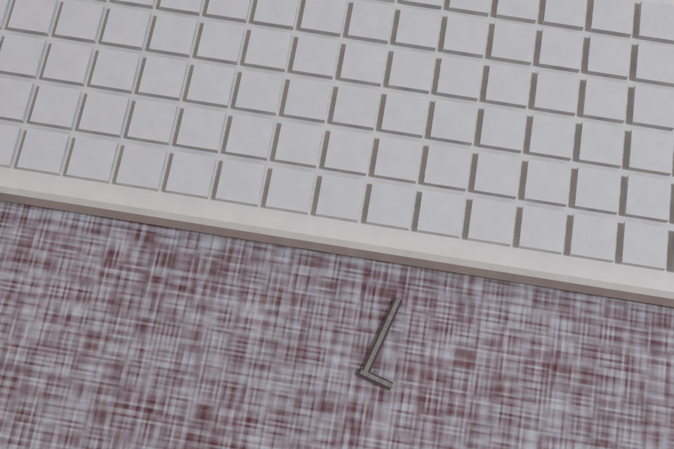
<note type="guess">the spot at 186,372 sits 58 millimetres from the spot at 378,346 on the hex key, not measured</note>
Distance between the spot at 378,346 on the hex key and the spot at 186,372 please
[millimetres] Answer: Around 71 millimetres, point to point.
